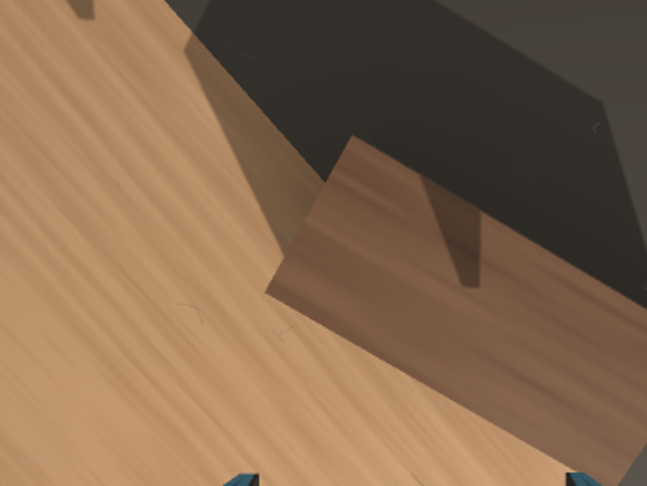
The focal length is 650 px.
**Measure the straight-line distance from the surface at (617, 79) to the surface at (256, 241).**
That's roughly 107 mm.

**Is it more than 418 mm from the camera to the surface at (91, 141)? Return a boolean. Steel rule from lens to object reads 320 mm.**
False

